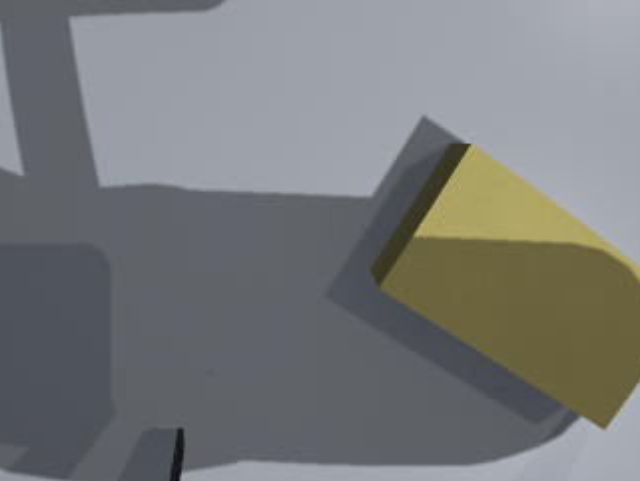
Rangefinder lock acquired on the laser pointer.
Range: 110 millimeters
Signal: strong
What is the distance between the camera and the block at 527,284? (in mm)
117 millimeters.
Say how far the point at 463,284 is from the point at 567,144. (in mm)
42 millimeters.
